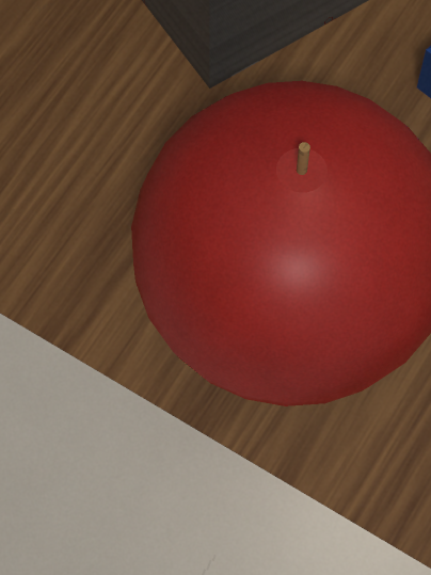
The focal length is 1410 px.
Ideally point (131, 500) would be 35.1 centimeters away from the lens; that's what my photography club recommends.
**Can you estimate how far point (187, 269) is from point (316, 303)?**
That's roughly 3.1 centimeters.

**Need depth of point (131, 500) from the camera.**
It's about 36.2 centimeters away.

